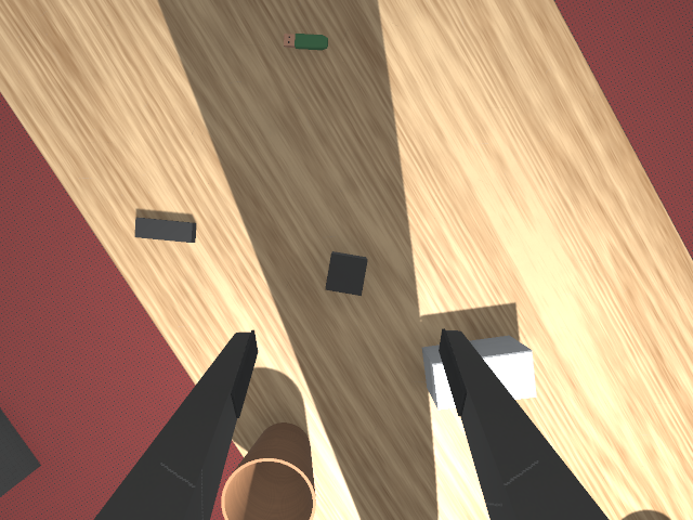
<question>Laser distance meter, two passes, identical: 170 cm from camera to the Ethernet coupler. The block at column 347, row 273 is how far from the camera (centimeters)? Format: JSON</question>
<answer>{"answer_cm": 38.8}</answer>
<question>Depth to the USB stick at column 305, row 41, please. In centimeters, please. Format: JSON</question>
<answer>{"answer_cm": 39.8}</answer>
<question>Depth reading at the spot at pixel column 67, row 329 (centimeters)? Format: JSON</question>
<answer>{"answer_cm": 126.2}</answer>
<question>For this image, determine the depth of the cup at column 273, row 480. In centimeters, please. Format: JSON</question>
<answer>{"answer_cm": 42.9}</answer>
